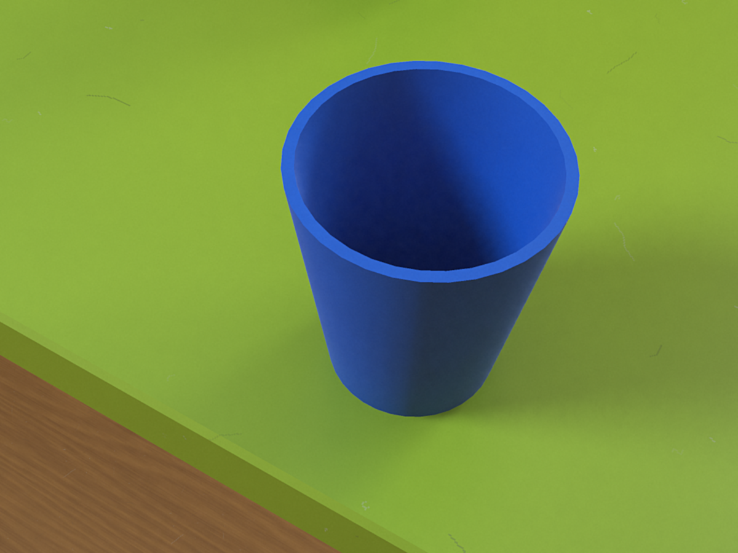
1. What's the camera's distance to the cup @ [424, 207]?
29.1 centimeters
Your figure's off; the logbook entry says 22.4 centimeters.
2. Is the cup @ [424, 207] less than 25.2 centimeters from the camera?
yes
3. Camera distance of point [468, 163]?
21.2 centimeters
